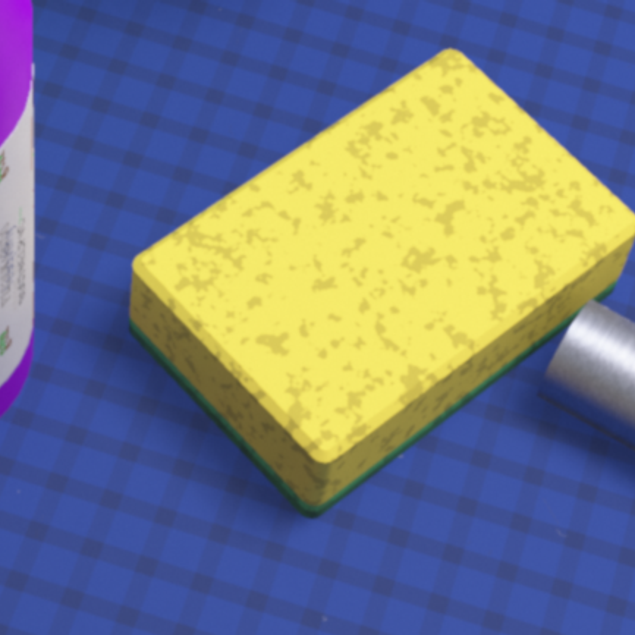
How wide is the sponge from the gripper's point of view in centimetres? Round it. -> 7 centimetres
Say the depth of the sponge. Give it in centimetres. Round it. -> 53 centimetres
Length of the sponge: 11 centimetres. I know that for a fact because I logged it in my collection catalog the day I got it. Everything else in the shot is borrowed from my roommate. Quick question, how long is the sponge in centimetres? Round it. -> 11 centimetres
